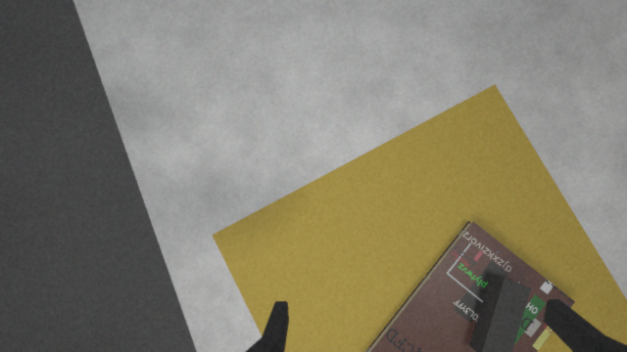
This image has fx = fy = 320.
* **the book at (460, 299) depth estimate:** 0.356 m
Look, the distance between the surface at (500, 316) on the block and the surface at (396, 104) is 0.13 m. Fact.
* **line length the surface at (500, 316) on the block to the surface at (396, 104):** 0.13 m
